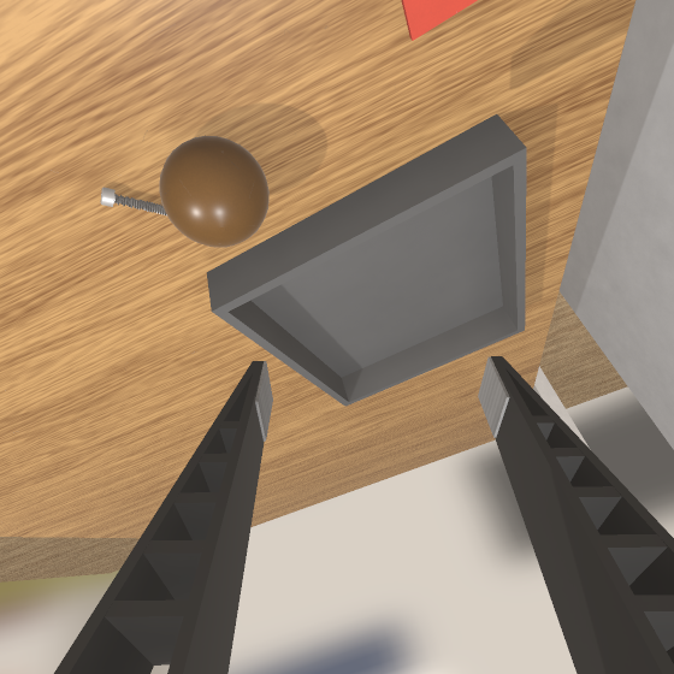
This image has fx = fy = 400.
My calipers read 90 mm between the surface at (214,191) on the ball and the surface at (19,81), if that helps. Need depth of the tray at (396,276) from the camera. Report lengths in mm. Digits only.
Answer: 345
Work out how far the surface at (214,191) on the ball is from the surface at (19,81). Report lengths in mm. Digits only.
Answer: 90
